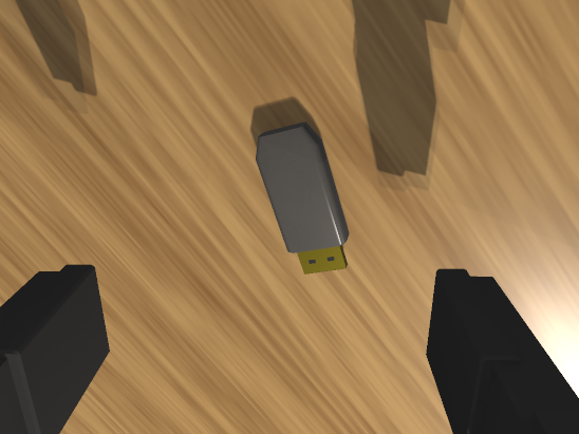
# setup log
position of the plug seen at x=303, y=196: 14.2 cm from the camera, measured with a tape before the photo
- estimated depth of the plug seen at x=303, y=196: 14.2 cm
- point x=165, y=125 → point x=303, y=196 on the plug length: 5 cm
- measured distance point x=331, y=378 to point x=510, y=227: 8.6 cm
